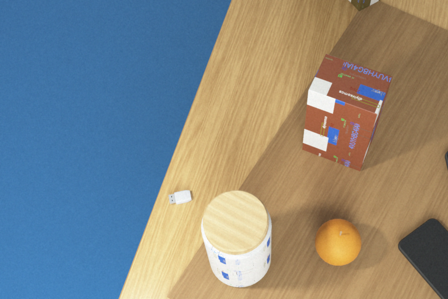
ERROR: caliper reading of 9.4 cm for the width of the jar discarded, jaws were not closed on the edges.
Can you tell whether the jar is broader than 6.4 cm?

yes

